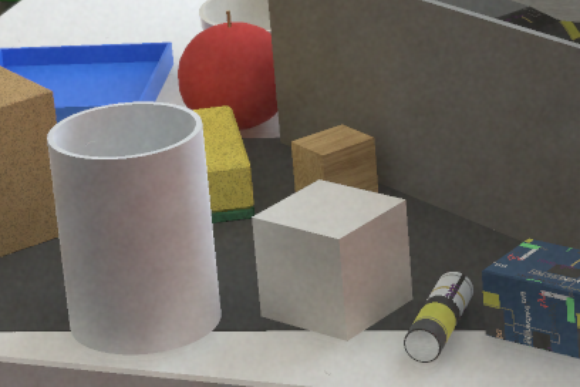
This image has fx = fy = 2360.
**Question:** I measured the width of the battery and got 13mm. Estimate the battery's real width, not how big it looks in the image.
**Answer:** 13mm

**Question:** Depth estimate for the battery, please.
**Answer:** approximately 872mm

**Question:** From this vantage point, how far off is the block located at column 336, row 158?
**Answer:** approximately 1003mm

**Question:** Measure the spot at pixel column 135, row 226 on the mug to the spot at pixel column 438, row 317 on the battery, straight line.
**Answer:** approximately 117mm

